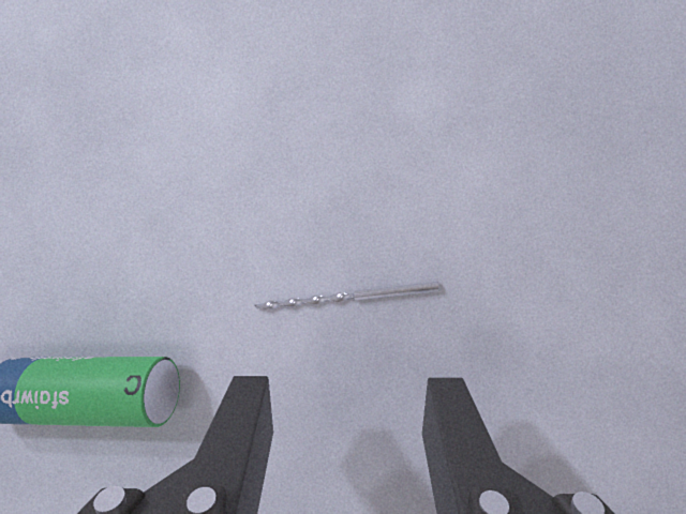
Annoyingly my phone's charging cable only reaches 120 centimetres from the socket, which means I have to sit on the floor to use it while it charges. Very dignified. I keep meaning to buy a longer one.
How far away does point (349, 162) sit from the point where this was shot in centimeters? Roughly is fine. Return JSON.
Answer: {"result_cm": 14}
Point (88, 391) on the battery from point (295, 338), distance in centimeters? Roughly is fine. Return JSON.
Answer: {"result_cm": 6}
